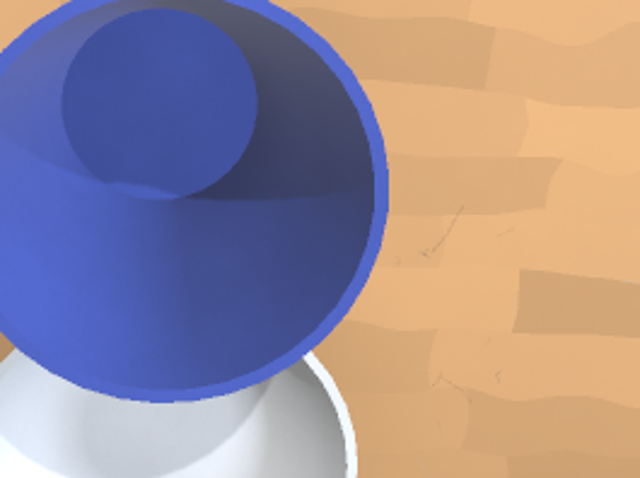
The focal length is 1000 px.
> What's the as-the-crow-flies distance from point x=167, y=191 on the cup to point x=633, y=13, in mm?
Close to 148 mm.
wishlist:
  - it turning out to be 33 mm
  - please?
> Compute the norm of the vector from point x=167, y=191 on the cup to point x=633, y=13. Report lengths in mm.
About 148 mm.
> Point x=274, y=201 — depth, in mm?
Estimated at 263 mm.
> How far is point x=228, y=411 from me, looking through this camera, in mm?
323 mm, roughly.
